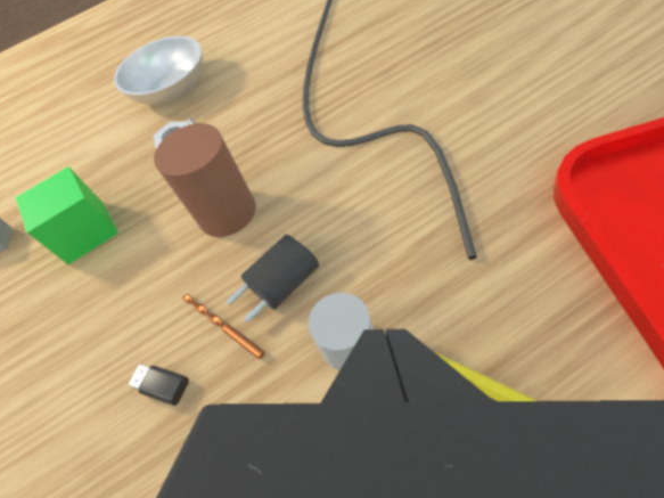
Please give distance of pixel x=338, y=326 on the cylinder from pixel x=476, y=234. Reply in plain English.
Roughly 117 mm.
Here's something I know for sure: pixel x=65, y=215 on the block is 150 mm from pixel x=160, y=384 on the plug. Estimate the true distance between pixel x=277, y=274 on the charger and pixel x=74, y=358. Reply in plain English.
I get 154 mm.
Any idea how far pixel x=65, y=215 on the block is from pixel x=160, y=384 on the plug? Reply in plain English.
I get 150 mm.
